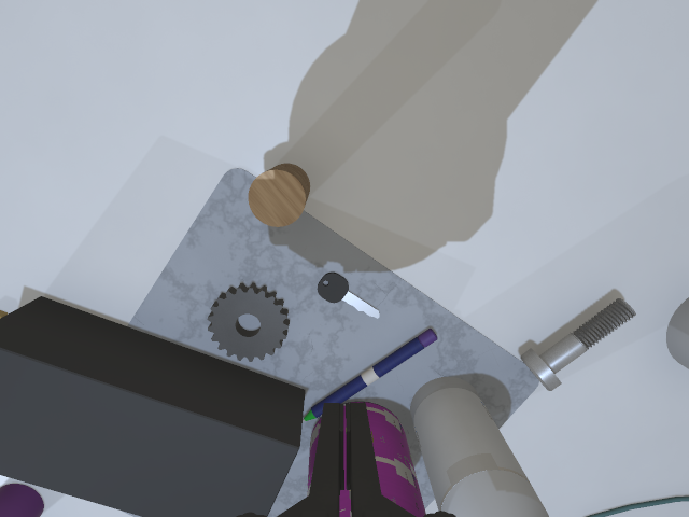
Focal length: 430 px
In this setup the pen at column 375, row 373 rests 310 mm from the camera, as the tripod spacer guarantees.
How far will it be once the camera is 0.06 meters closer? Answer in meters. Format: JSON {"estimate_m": 0.25}
